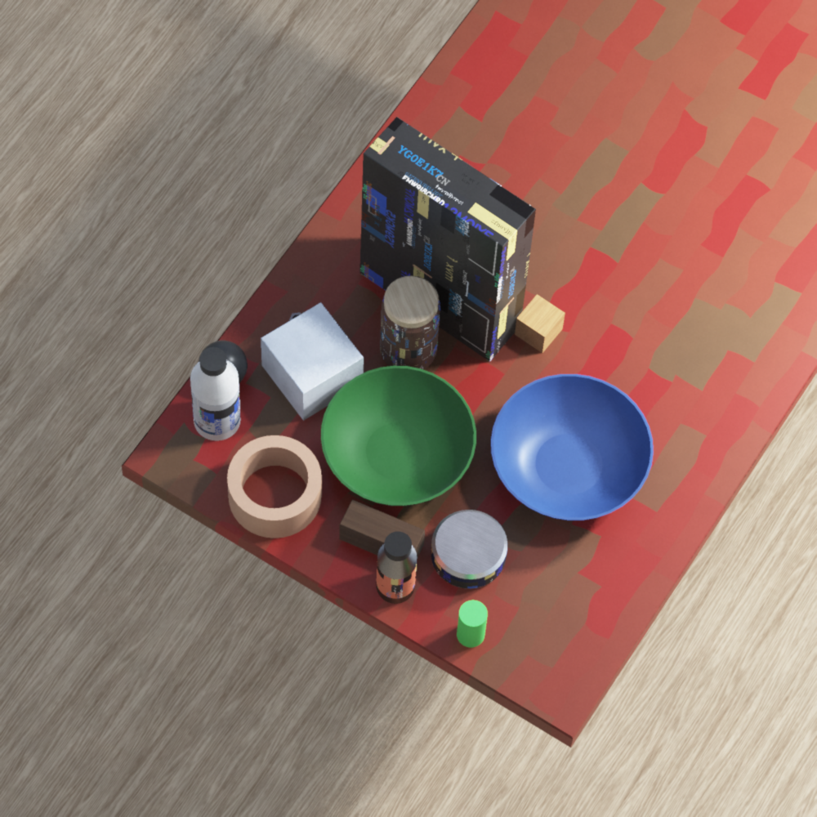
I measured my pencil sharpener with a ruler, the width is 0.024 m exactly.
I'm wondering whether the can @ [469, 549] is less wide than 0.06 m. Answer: Nope.
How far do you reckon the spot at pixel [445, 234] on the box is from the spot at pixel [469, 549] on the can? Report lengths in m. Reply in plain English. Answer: A string stretched from the spot at pixel [445, 234] on the box to the spot at pixel [469, 549] on the can would measure 0.35 m.
